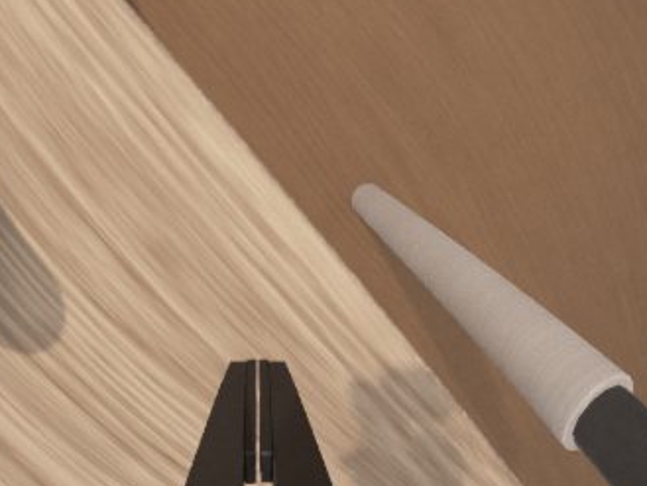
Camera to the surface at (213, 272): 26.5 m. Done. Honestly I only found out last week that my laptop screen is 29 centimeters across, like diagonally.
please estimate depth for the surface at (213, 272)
About 26.5 centimeters, going by the photo. Is 26.5 m a typo?
